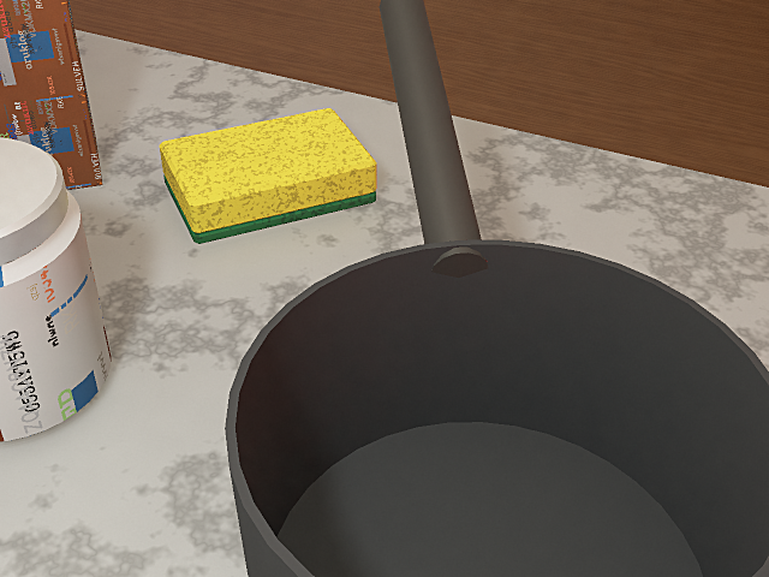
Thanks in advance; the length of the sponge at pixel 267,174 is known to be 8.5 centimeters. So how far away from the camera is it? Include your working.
Physical span ≈ 8.5 cm (from the question)
Edges: (171, 194), (369, 154)
Span in pixels = sqrt((369 - 171)^2 + (194 - 154)^2) = 202 px
Focal length ≈ 990 px
Depth = focal length * physical span / span in pixels = 990 * 8.5 / 202 = 41.7 cm
